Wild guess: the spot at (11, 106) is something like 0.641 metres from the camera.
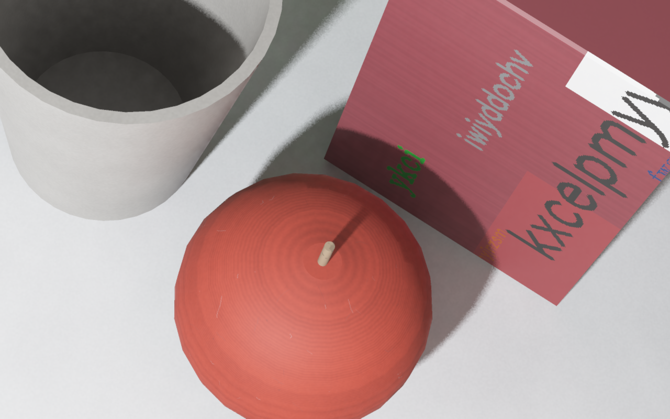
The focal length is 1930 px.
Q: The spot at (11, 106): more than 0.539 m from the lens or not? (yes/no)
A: No.
